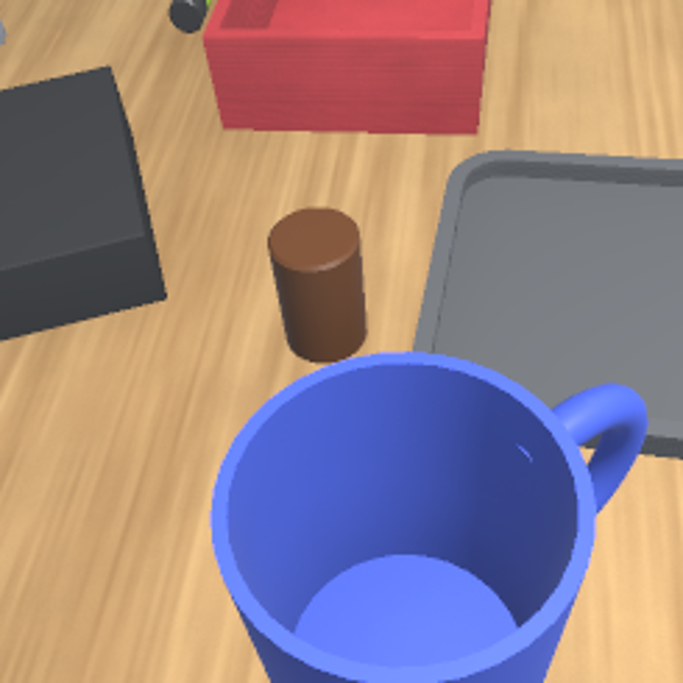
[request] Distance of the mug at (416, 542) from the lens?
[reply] 8.9 inches
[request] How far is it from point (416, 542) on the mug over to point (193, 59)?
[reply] 11.4 inches
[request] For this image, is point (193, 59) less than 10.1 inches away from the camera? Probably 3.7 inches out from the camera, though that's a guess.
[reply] no
